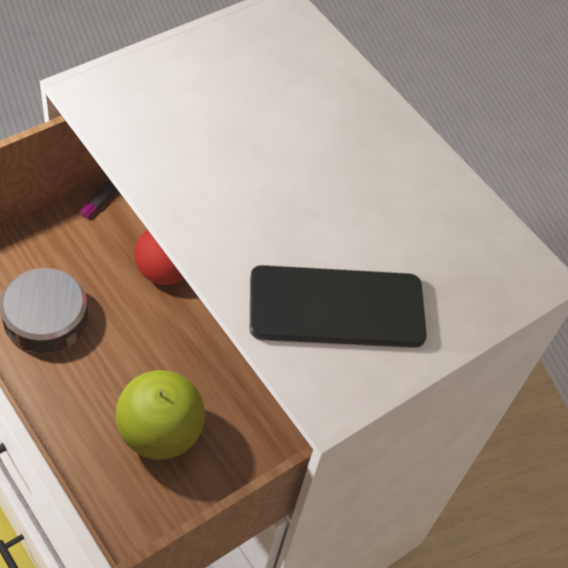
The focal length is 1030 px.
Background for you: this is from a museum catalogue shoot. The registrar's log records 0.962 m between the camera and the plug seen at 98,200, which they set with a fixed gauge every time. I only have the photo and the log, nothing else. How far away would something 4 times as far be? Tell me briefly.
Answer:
It works out to 3.848 m.
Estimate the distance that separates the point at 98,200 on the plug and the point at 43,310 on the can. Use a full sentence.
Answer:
The 3D distance between the point at 98,200 on the plug and the point at 43,310 on the can comes to 0.141 m.
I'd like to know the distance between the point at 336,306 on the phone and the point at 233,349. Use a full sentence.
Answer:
Measured in 3D, the distance from the point at 336,306 on the phone to the point at 233,349 is 0.169 m.
